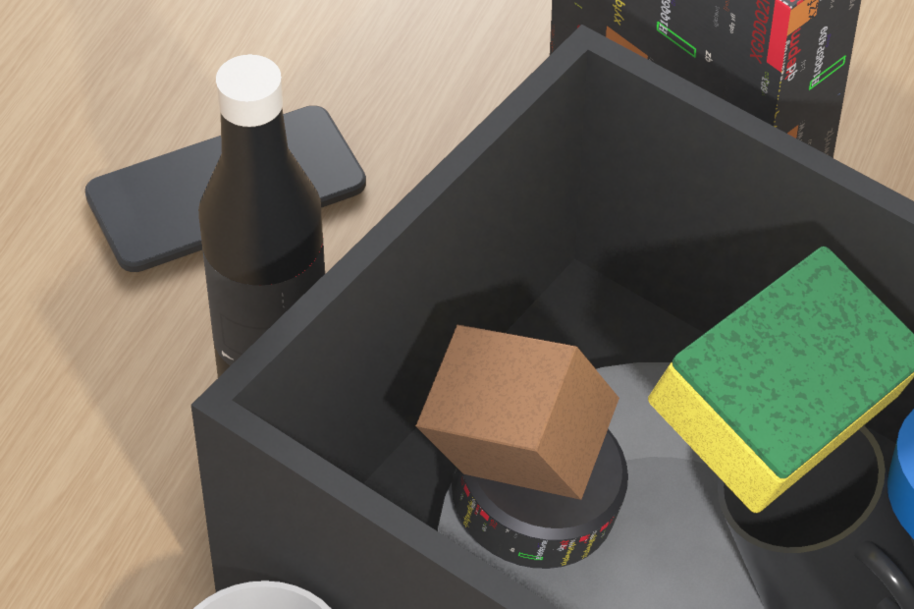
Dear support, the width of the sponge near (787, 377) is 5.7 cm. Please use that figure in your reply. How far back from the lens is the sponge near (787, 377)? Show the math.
Actual span ≈ 5.7 cm, as given
Opposite edges: (734, 311), (843, 441)
Span in pixels = √((843 − 734)² + (441 − 311)²) = 170 px
Focal length ≈ 2430 px
Distance = focal length × actual span ÷ span in pixels = 2430 × 5.7 ÷ 170 = 81.5 cm
